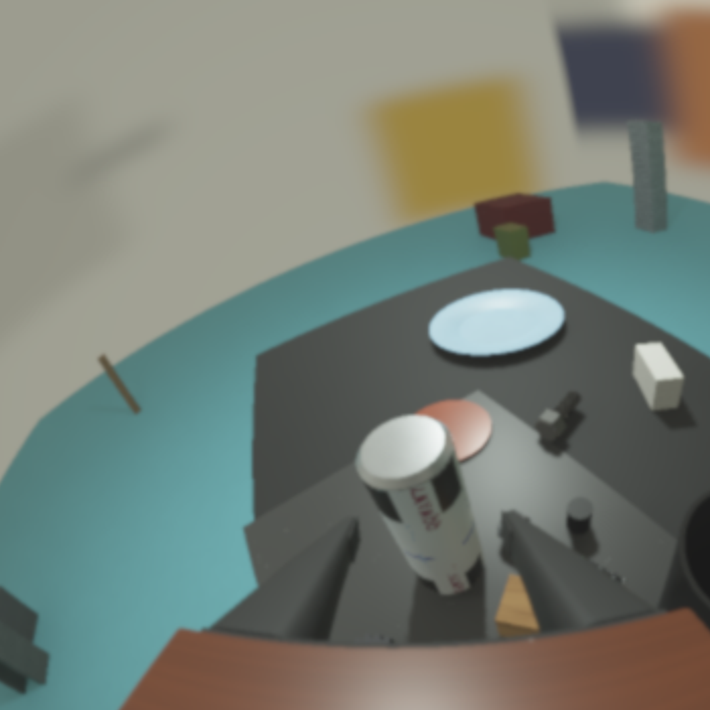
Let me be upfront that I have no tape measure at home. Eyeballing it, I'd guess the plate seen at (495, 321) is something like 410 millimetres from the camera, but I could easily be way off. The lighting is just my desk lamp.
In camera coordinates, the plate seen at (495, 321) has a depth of 540 millimetres.
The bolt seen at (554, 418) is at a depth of 311 millimetres.
